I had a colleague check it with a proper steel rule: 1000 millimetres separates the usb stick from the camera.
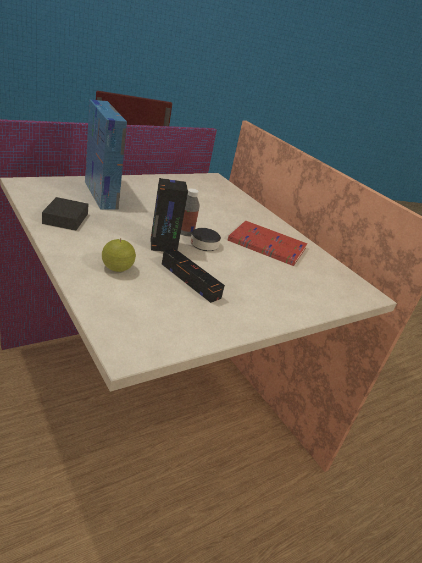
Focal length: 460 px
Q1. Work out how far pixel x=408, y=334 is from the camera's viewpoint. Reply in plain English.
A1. Around 2652 millimetres.

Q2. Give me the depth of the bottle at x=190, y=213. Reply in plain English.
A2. Roughly 1333 millimetres.

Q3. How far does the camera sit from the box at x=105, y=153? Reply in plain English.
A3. Maybe 1316 millimetres.

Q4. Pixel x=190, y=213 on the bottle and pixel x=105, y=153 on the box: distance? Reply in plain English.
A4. Around 297 millimetres, point to point.

